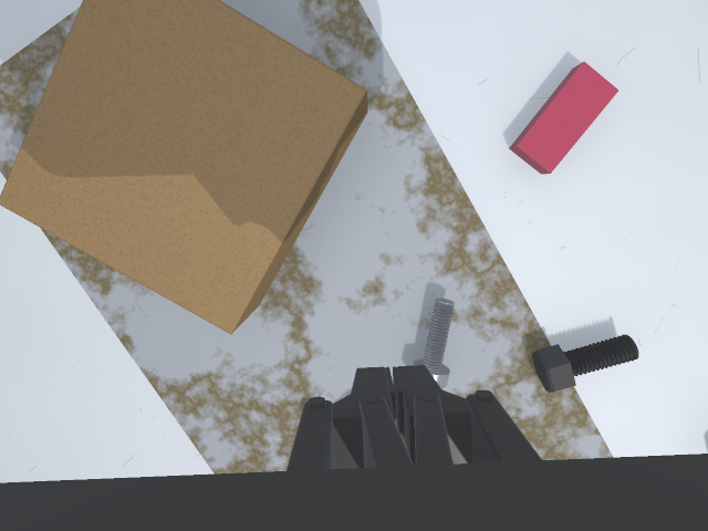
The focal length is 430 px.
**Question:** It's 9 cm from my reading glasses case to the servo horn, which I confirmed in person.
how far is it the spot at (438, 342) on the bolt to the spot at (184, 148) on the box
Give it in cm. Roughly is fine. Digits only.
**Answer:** 17

